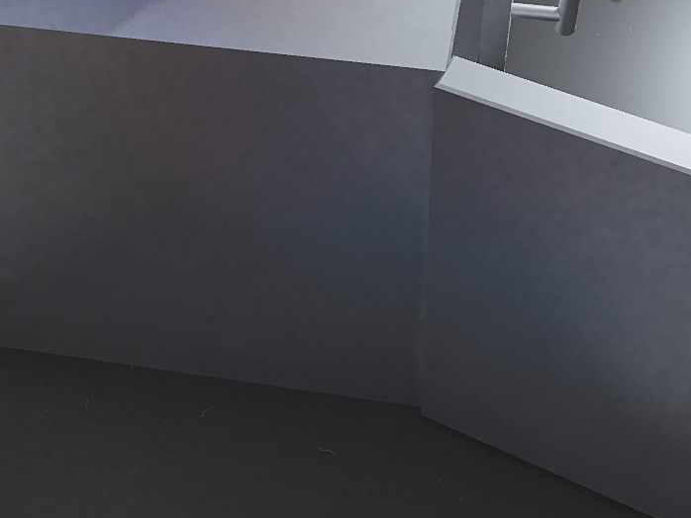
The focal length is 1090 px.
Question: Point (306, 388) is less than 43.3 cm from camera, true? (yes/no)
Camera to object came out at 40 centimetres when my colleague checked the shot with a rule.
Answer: yes

